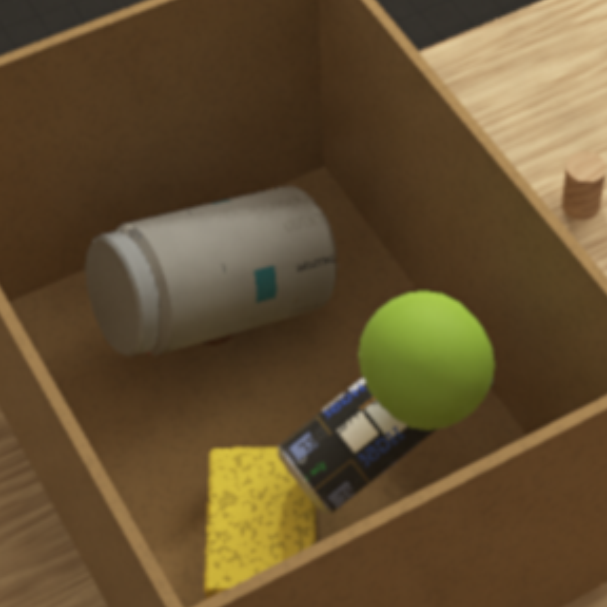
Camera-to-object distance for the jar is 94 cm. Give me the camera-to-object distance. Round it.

According to the information above, 94 cm.

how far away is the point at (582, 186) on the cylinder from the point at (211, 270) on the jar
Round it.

I get 25 cm.

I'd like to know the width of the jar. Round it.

7 cm

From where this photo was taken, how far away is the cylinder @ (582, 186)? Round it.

107 cm from the camera.

